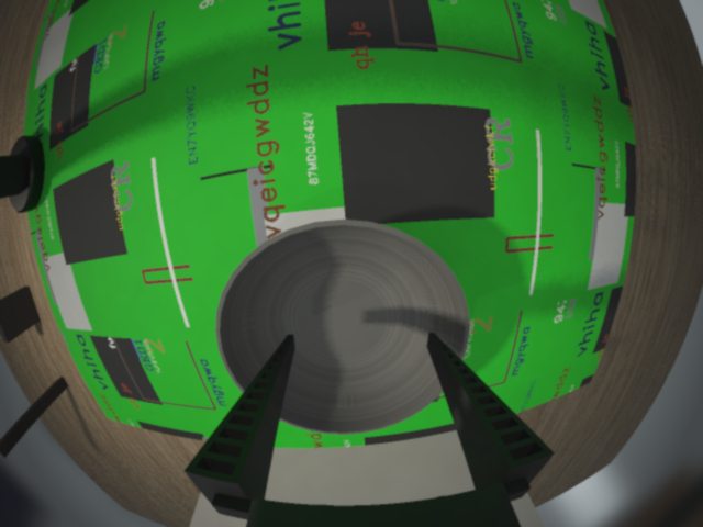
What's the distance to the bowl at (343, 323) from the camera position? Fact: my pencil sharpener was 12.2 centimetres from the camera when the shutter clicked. It's 20.3 centimetres away.
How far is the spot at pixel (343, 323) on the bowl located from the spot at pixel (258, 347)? The distance is about 6.6 centimetres.
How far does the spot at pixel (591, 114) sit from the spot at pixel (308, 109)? Estimated: 25.9 centimetres.
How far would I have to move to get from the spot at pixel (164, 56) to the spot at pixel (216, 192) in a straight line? Somewhere around 13.1 centimetres.
